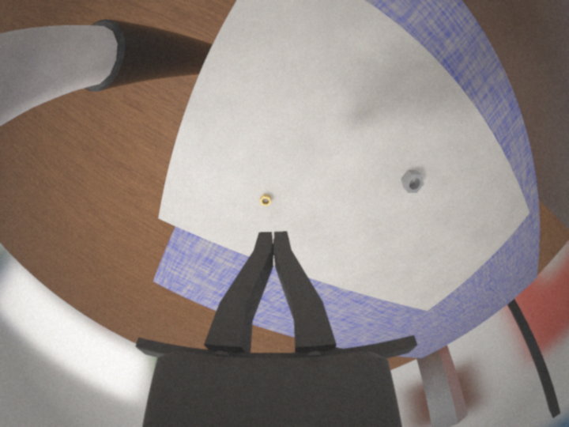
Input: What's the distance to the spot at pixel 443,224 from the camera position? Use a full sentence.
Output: The spot at pixel 443,224 sits 0.298 m from the camera.
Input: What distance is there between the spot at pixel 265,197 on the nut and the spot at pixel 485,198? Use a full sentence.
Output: A straight line from the spot at pixel 265,197 on the nut to the spot at pixel 485,198 would be 0.36 m long.
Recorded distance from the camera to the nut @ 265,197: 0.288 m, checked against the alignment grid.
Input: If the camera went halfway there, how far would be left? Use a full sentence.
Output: That would be 0.144 m.
